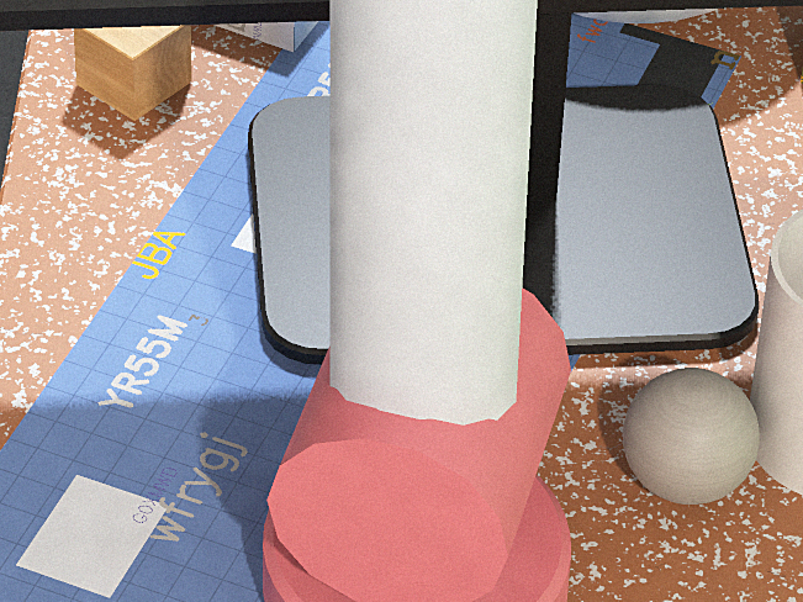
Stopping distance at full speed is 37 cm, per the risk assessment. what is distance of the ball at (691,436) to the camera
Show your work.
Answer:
Physical span ≈ 5.6 cm
Opposite edges: (623, 436), (759, 436)
Span in pixels = 759 - 623 = 136 px
Focal length ≈ 3390 px
Depth = focal length * physical span / span in pixels = 3390 * 5.6 / 136 = 139.6 cm
